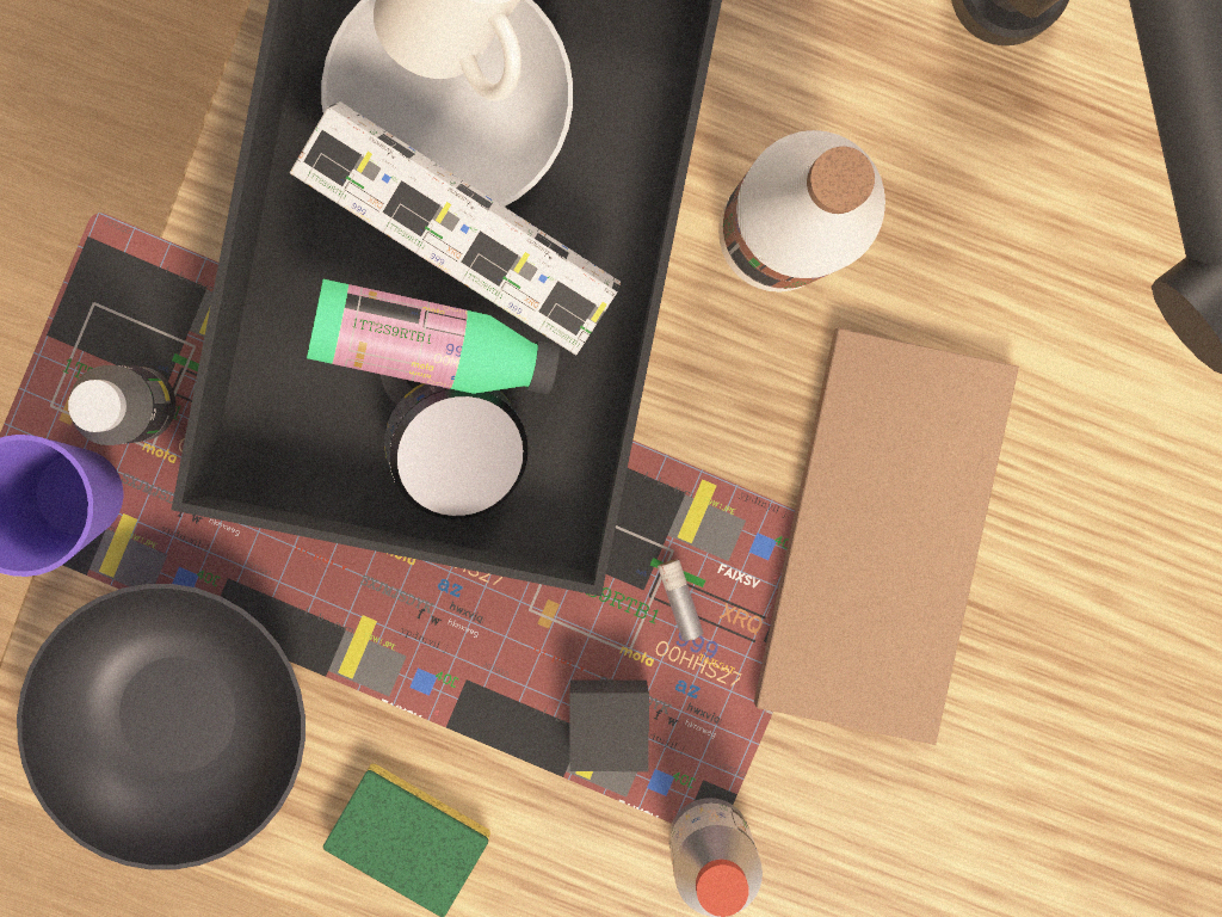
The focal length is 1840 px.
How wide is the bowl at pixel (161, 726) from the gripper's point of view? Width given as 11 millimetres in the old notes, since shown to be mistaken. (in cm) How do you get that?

Distance ≈ 112.7 cm
Opposite edges: (17, 727), (304, 727)
Apparent size = 304 - 17 = 287 px
Real size = distance * apparent size / focal length = 112.7 * 287 / 1840 = 17.6 cm
